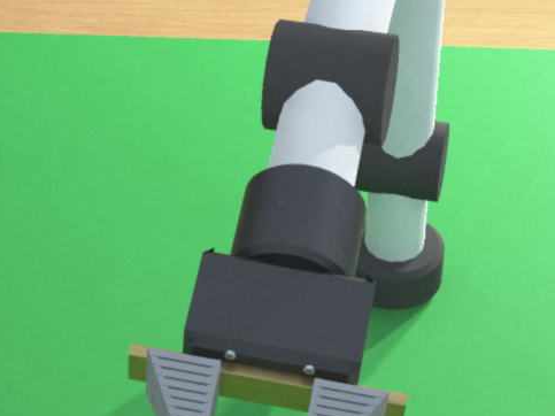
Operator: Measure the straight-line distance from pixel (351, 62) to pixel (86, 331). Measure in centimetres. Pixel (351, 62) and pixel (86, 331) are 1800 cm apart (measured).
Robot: Roughly 51 cm. The 1800 cm figure must have the wrong number or unit.
